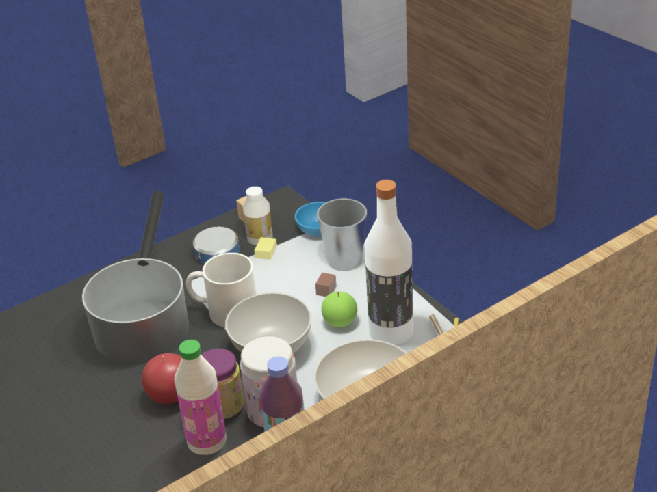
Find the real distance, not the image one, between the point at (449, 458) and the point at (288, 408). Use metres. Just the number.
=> 0.31
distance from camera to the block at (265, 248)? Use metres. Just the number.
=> 2.07
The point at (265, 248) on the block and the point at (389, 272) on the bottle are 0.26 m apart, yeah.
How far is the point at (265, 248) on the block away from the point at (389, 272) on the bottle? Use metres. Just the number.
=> 0.26
